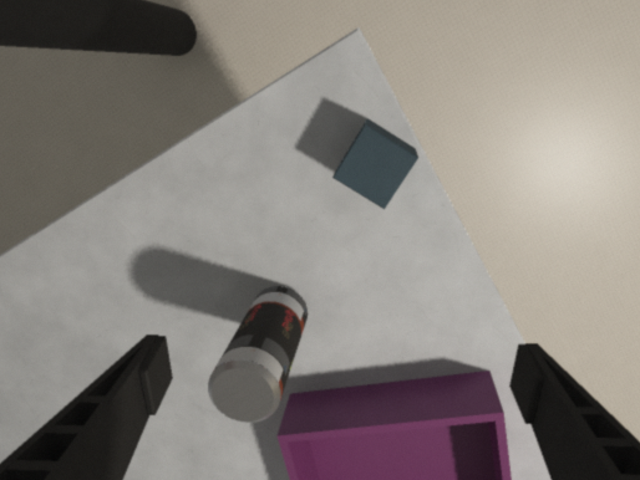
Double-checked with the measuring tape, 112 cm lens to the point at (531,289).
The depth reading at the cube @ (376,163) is 37.5 cm.
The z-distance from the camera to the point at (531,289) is 112 cm.
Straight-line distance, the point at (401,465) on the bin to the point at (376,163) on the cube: 33.1 cm.
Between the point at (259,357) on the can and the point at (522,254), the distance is 89.2 cm.
